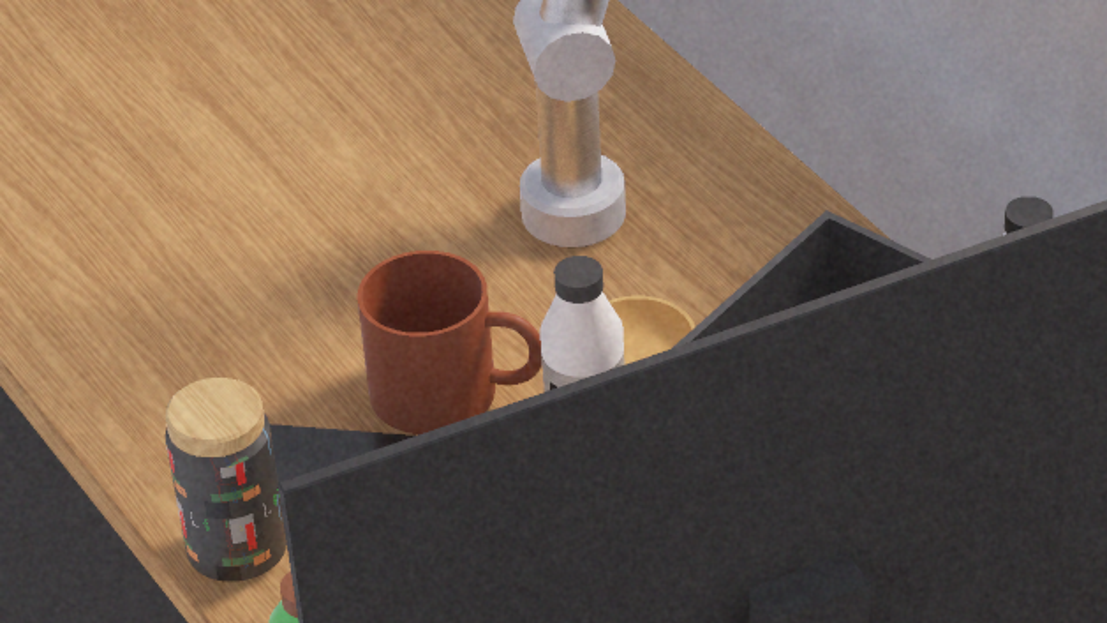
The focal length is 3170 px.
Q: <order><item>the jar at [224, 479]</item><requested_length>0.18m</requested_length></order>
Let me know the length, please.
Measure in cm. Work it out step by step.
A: Depth ~ 194.4 cm
Endpoints: (207, 378), (244, 579)
Size in pixels = sqrt((244 - 207)**2 + (579 - 378)**2) = 204 px
True size = depth * size in pixels / focal length = 194.4 * 204 / 3170 = 12.5 cm
